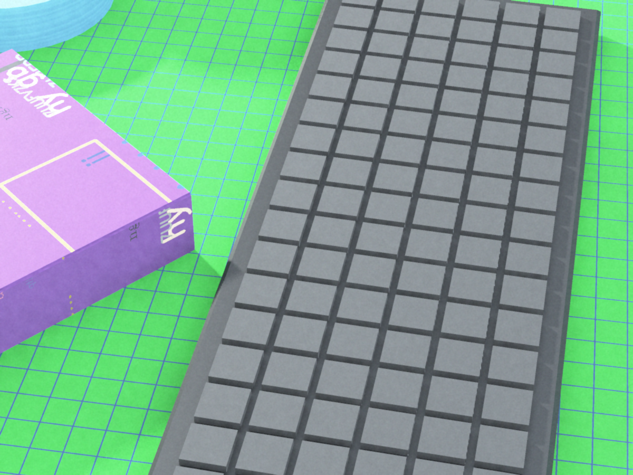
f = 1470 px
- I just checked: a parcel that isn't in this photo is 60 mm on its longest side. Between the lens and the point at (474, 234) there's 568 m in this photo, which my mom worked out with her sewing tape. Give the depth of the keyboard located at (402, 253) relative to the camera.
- about 562 mm
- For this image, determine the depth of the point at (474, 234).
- Roughly 568 mm. The 568 m figure must have the wrong number or unit.
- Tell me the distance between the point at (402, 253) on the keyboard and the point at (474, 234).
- about 30 mm
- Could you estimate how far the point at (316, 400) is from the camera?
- about 500 mm
